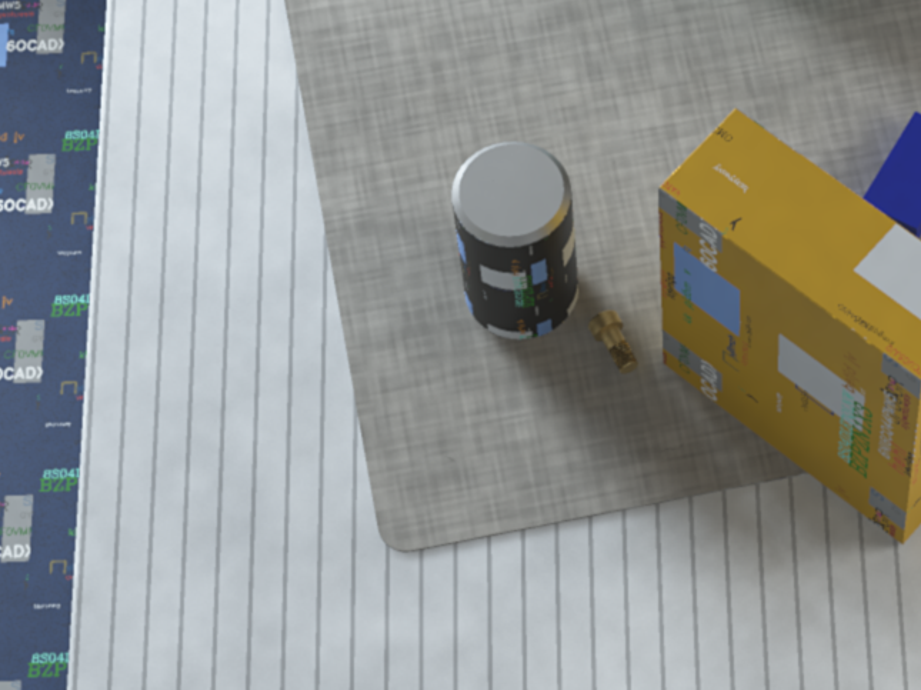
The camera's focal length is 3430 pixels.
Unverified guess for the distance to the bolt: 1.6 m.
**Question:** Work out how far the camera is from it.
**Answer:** 1.96 m.

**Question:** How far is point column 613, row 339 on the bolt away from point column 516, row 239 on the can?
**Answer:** 0.12 m.

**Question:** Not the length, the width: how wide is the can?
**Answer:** 0.06 m.

